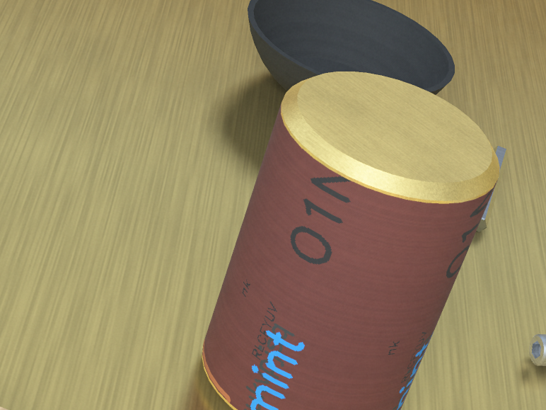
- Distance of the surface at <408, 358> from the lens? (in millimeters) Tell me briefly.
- About 507 mm.
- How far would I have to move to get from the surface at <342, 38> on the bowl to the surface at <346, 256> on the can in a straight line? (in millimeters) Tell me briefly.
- Around 315 mm.
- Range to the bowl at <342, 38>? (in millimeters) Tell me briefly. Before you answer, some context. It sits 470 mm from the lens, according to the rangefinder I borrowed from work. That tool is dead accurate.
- The depth is 470 mm.
